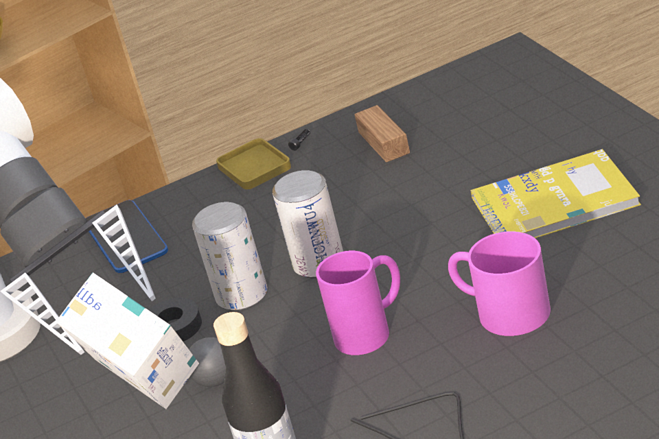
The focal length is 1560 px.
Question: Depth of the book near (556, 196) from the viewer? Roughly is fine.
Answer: The range from the camera to the book near (556, 196) is 194 centimeters.

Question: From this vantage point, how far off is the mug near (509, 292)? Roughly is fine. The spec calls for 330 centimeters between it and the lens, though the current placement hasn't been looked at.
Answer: The depth of the mug near (509, 292) is 172 centimeters.

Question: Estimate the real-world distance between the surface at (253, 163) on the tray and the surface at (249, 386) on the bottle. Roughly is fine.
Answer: The vector from the surface at (253, 163) on the tray to the surface at (249, 386) on the bottle has a length of 70 centimeters.

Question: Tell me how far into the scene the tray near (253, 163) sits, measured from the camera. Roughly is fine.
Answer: The camera sees the tray near (253, 163) at a depth of 218 centimeters.

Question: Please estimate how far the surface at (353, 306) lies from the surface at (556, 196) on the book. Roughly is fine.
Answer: Measured in 3D, the distance from the surface at (556, 196) on the book to the surface at (353, 306) is 34 centimeters.

